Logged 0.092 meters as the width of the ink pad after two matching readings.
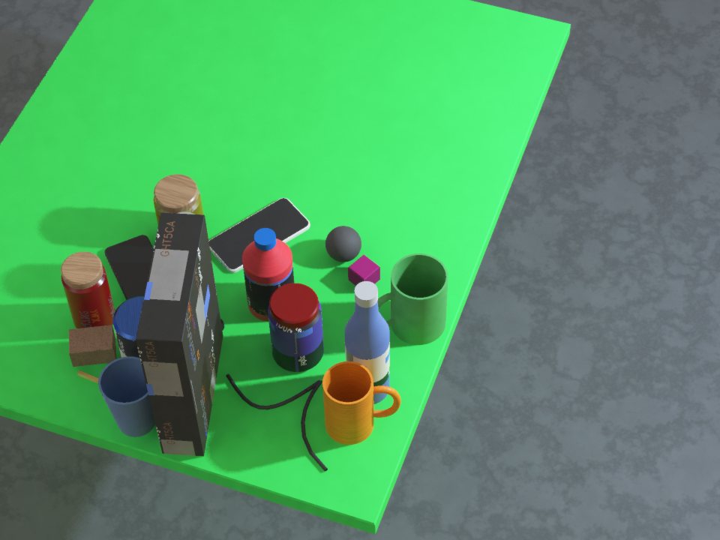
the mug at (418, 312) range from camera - 2.2 meters
